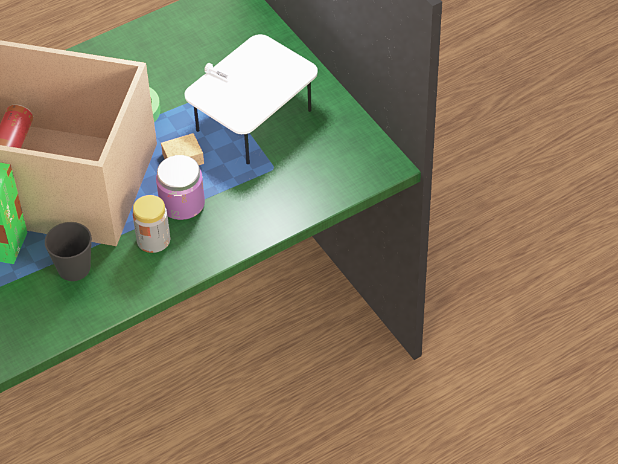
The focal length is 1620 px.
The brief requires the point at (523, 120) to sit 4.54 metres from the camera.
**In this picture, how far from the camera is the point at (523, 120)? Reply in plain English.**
Along the camera's viewing axis, the point at (523, 120) is 4 metres out.

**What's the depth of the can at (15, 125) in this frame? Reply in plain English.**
The distance between the lens and the can at (15, 125) is 3.03 metres.

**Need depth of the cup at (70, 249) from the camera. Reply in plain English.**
The depth of the cup at (70, 249) is 2.95 metres.

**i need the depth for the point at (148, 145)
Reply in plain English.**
The depth of the point at (148, 145) is 3.08 metres.

